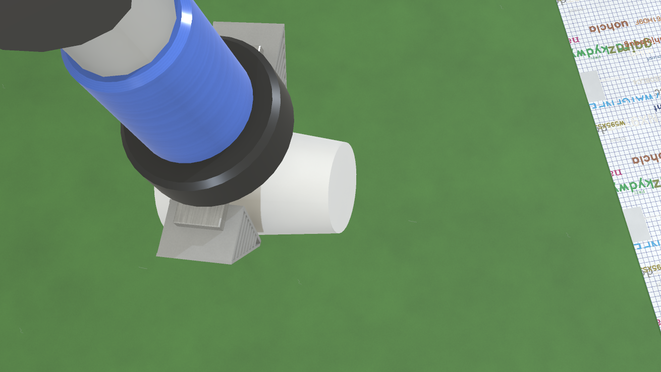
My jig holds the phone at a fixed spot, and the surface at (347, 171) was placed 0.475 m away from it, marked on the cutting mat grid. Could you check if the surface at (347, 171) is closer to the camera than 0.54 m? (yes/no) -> yes
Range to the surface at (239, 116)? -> 0.395 m
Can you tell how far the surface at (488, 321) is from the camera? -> 0.69 m
